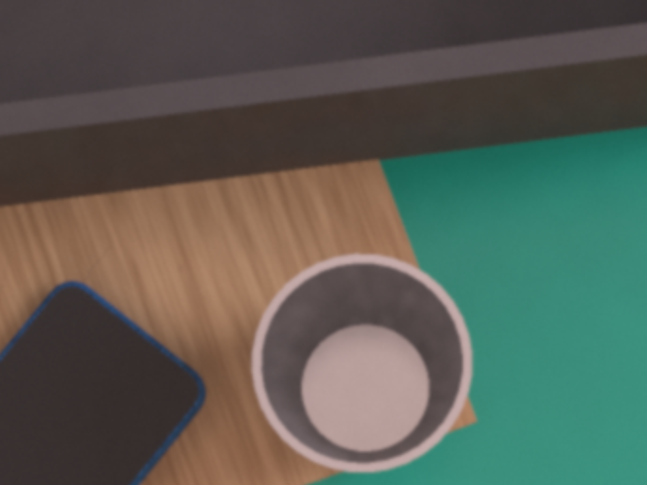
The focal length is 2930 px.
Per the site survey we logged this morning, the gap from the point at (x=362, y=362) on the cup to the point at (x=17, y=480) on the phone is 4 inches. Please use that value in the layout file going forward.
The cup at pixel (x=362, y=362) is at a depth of 32 inches.
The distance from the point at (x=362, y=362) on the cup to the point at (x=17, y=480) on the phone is 4 inches.
